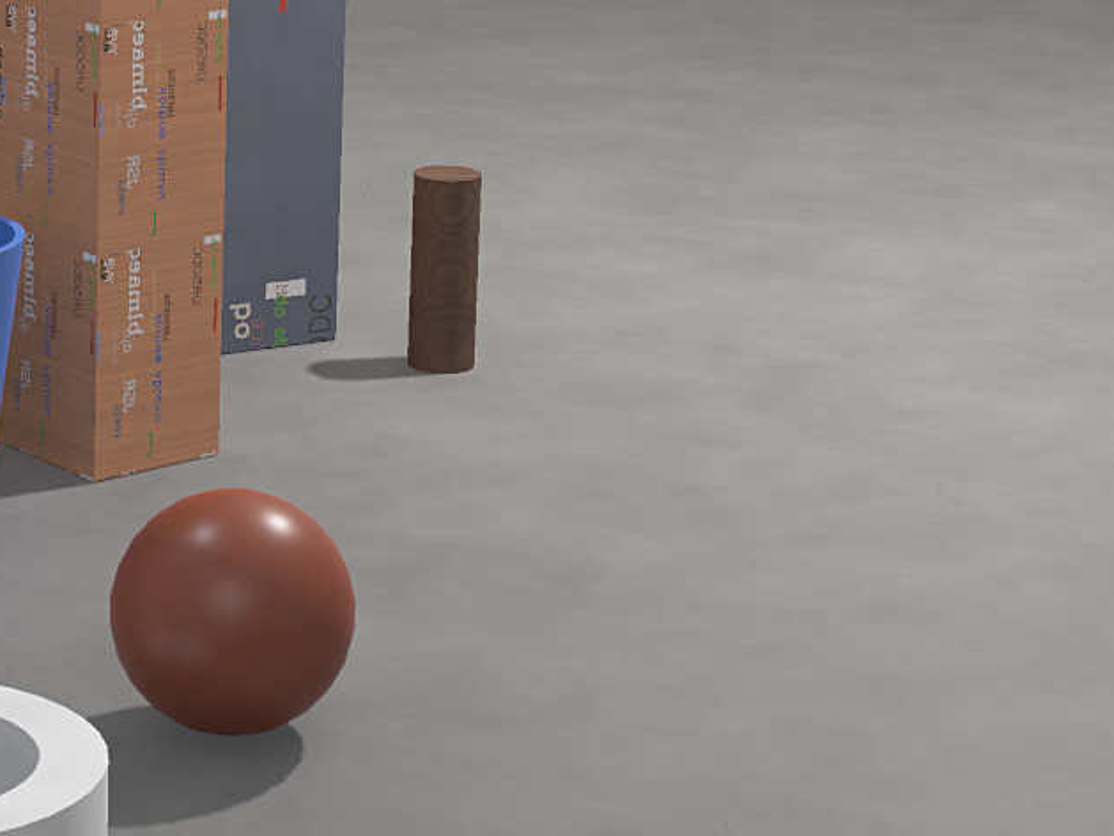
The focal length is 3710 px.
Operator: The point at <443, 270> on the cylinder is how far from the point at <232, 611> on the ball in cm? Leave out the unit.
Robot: 38.5
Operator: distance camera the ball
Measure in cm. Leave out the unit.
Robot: 97.1
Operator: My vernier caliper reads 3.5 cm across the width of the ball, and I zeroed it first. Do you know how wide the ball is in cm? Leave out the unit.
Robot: 3.5
